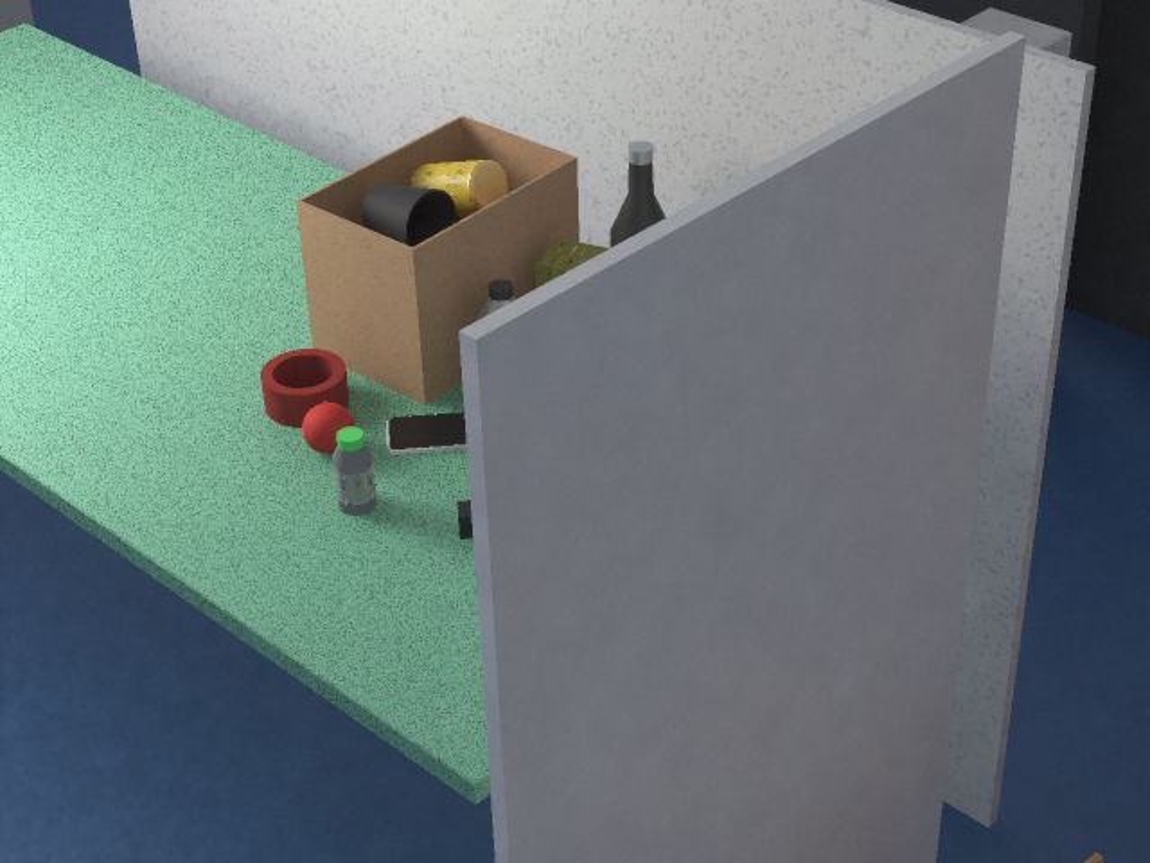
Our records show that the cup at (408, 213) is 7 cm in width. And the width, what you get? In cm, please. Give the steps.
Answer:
Real size = 7.0 cm (from the question)
There's nothing to calculate: the width is 7.0 cm.
